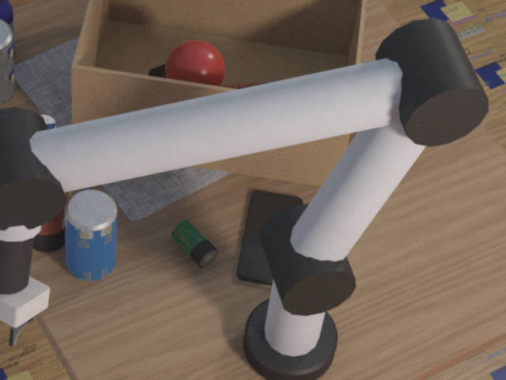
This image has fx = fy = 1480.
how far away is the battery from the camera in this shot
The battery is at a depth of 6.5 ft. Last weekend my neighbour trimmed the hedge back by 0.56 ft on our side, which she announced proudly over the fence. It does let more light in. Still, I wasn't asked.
6.5 ft.

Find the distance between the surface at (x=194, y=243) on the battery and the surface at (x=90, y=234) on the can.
0.5 ft.

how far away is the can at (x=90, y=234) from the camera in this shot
6.2 ft.

